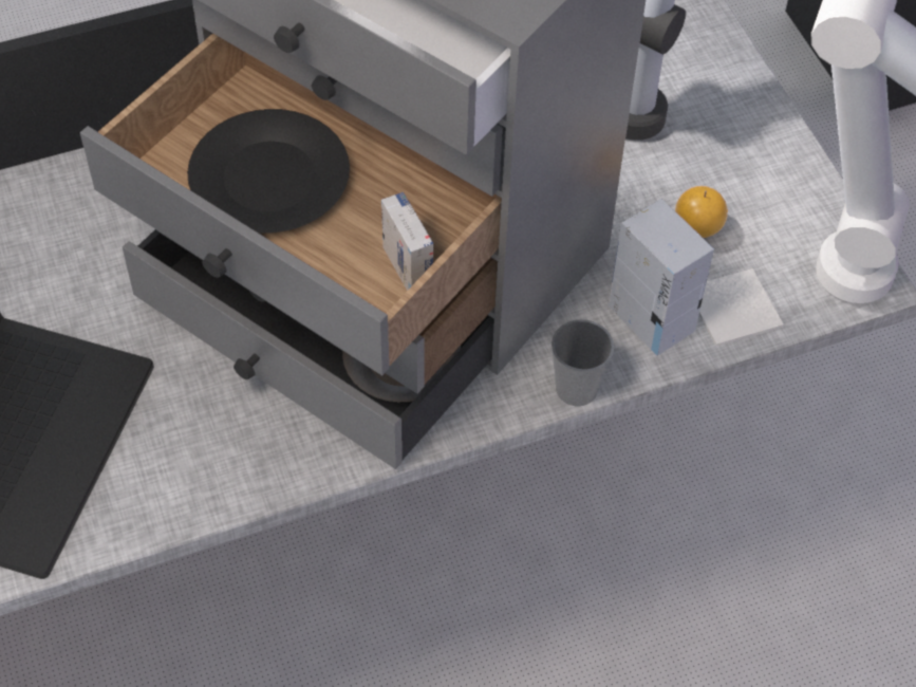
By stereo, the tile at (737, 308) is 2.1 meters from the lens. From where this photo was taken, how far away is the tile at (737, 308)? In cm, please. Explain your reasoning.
Distance: about 210.0 cm (from the question)
Answer: 210.0 cm
